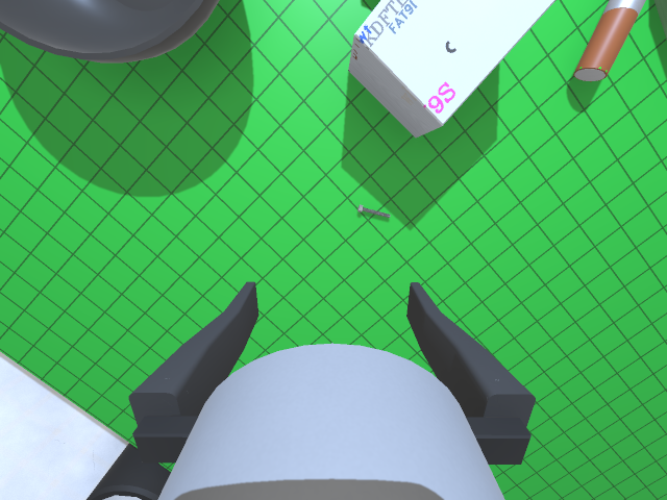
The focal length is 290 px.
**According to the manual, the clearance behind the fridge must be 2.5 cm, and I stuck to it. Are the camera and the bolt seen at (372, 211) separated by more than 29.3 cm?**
No.

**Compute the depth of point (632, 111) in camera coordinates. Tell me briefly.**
Close to 20.6 cm.

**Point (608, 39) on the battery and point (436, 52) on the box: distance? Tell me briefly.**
Looks like 12.5 cm.

